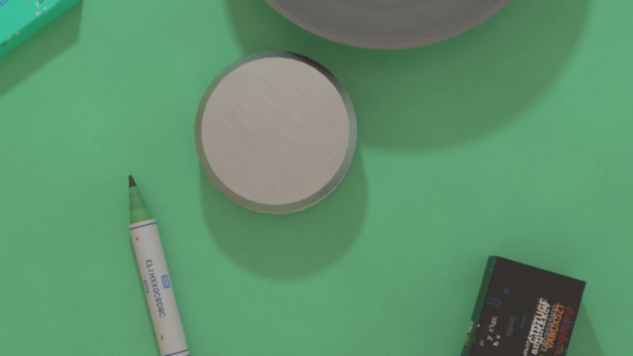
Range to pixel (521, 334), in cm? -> 83
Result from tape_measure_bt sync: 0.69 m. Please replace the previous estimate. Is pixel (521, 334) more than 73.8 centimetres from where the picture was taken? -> no
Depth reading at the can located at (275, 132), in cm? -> 69.8
